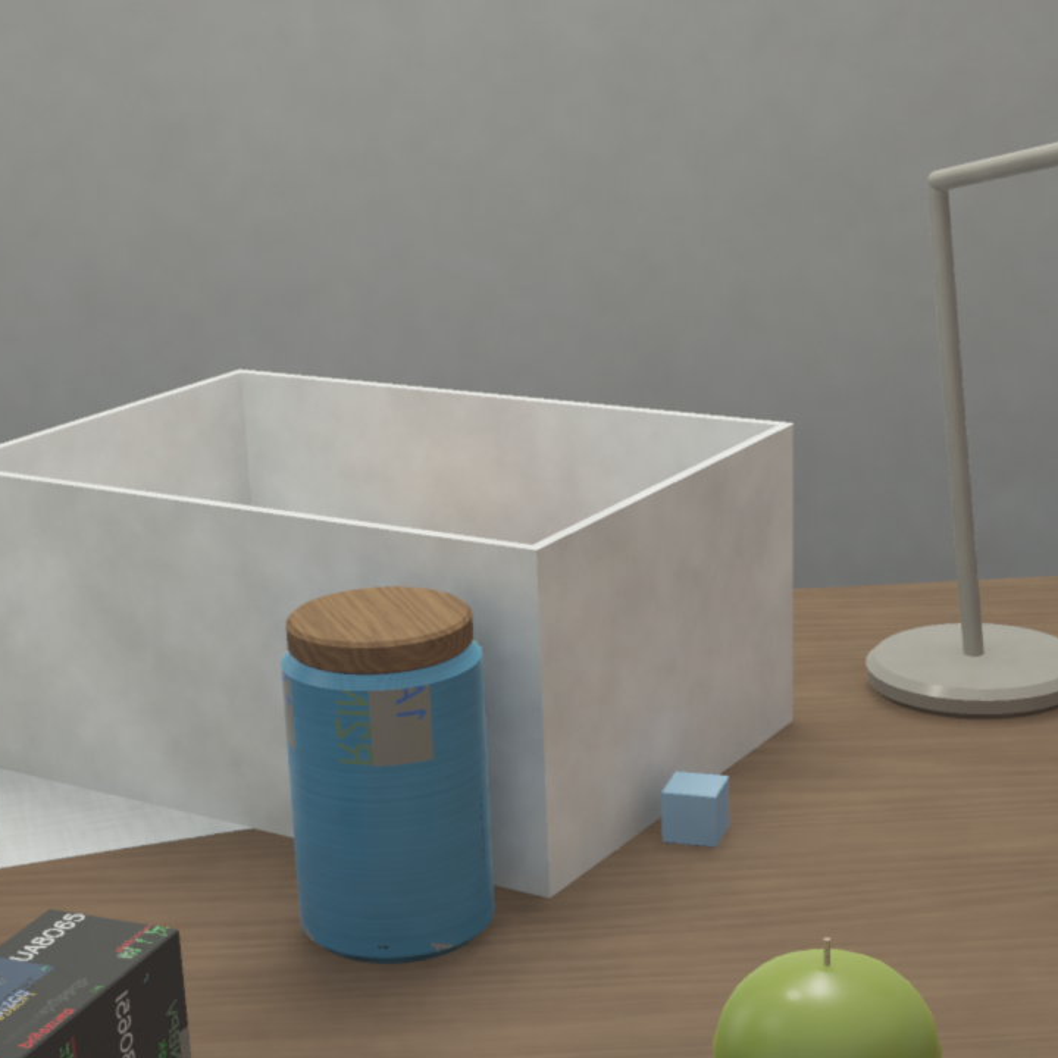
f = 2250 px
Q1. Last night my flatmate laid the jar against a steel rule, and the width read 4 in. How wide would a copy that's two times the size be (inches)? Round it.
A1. 8 in.

